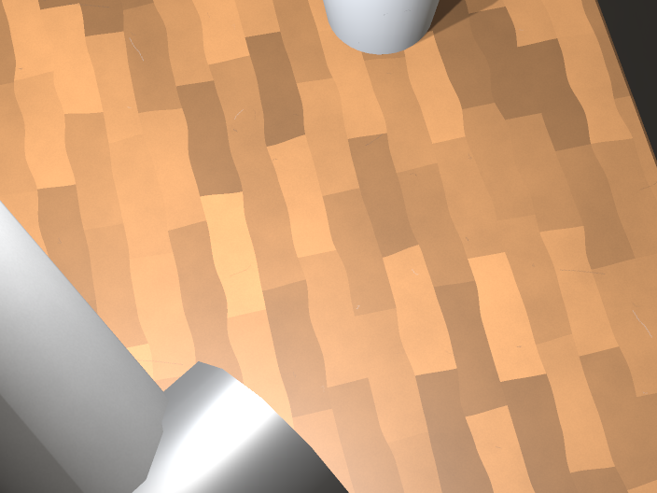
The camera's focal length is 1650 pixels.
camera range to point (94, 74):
36.3 inches
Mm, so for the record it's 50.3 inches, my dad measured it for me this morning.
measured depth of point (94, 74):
50.3 inches
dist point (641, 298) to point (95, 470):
22.5 inches
